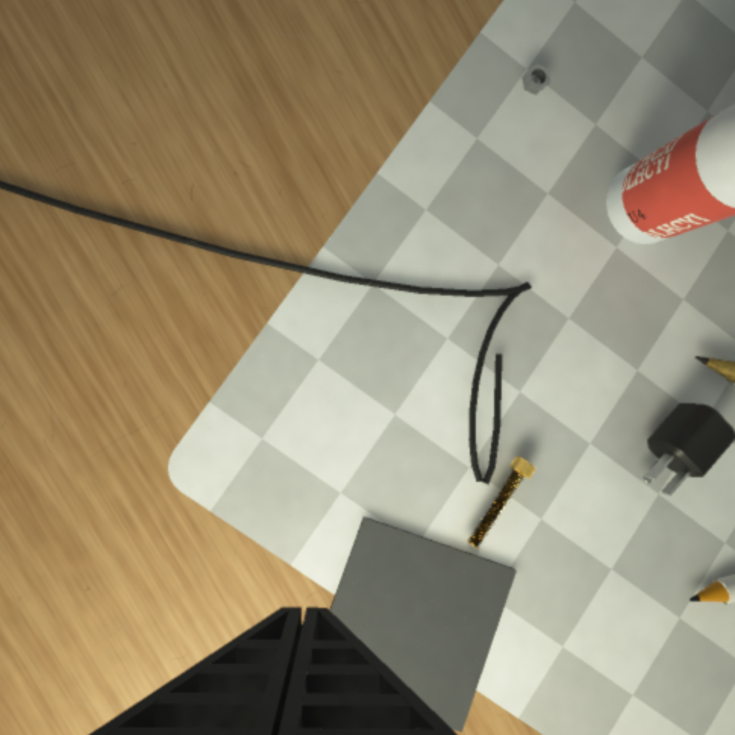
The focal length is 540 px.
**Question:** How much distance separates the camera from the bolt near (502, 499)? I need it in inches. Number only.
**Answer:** 11.6

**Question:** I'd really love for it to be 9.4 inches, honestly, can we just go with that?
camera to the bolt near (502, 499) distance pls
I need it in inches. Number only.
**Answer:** 11.6

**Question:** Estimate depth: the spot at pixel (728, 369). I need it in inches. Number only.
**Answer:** 12.3

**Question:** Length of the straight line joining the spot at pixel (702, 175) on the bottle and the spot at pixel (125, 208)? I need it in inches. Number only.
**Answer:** 11

